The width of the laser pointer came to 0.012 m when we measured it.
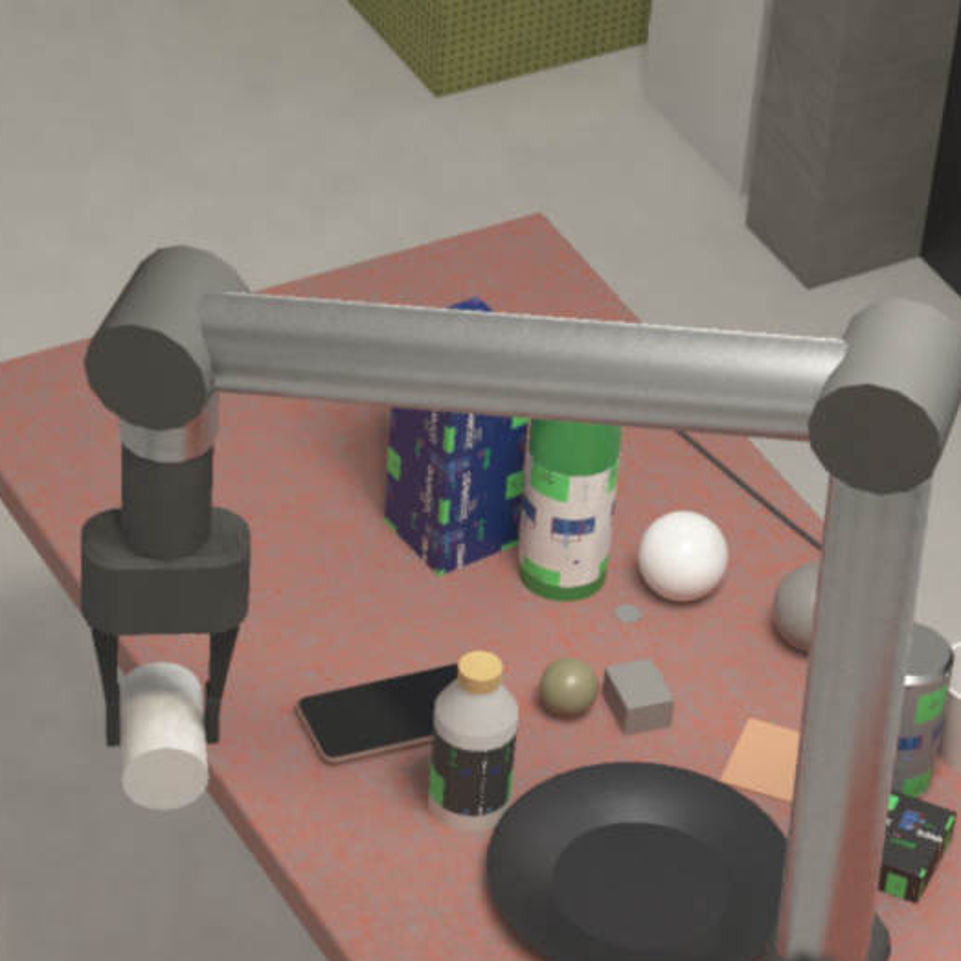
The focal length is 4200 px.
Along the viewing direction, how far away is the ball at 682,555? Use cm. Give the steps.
Physical size ≈ 6.5 cm
Endpoints: (651, 587), (714, 525)
Size in the image = √((714 - 651)² + (587 - 525)²) = 88 px
Depth = focal length · physical size / size in the image = 4200 · 6.5 / 88 = 310.2 cm
